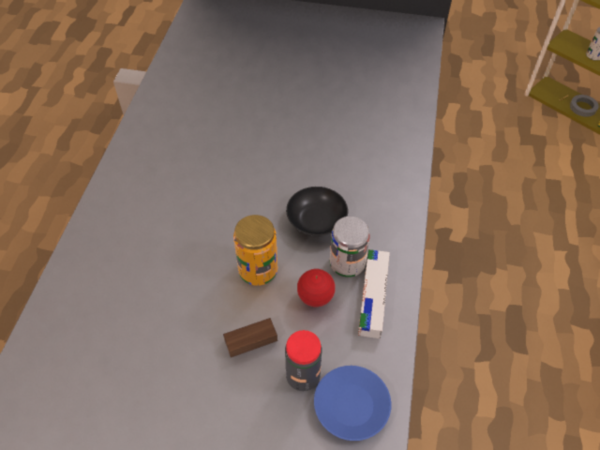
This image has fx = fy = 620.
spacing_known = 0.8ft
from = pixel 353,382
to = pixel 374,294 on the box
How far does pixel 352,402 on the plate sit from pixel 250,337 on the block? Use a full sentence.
Going straight from pixel 250,337 on the block to pixel 352,402 on the plate covers 1ft.

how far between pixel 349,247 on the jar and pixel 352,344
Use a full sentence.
Measured in 3D, the distance from pixel 349,247 on the jar to pixel 352,344 is 0.8ft.

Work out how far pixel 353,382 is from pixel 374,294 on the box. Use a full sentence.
The straight-line distance between pixel 374,294 on the box and pixel 353,382 is 0.8ft.

